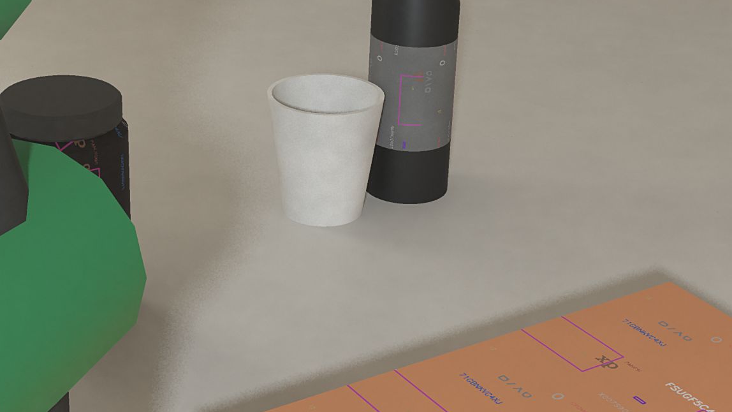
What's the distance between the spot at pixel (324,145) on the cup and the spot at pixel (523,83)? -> about 348 millimetres
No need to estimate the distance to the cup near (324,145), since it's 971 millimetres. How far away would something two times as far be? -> 1942 millimetres
